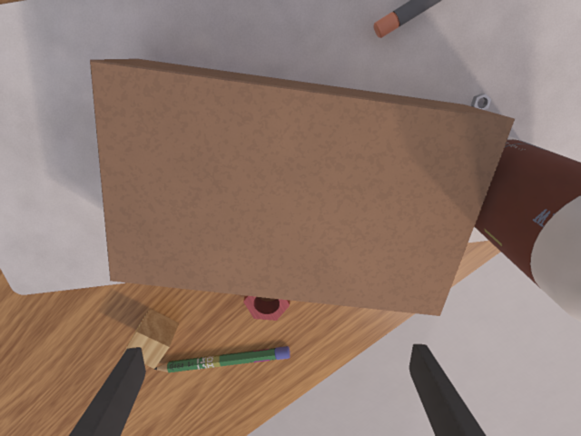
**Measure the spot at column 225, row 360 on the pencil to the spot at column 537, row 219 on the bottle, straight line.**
around 26 centimetres

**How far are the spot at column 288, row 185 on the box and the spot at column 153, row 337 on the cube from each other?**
around 18 centimetres

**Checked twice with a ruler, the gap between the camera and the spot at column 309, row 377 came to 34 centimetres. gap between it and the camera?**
34 centimetres

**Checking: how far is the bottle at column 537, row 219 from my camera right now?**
around 16 centimetres

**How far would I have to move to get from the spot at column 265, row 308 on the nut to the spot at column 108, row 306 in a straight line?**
around 14 centimetres

